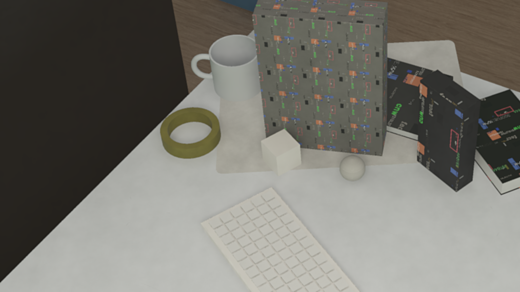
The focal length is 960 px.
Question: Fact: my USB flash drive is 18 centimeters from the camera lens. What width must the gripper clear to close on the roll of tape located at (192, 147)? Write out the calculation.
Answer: Depth ≈ 163.2 cm
Endpoints: (161, 138), (219, 127)
Size in the image = sqrt((219 - 161)^2 + (138 - 127)^2) = 59 px
True size = depth * size in the image / focal length = 163.2 * 59 / 960 = 10.0 cm
